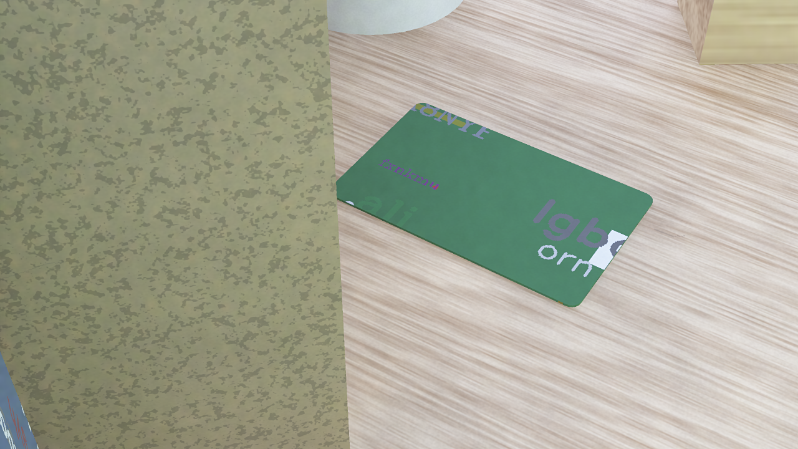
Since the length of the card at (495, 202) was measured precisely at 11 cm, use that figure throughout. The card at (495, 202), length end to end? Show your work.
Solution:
Actual size = 11.0 cm (your figure)
Answer: 11.0 cm
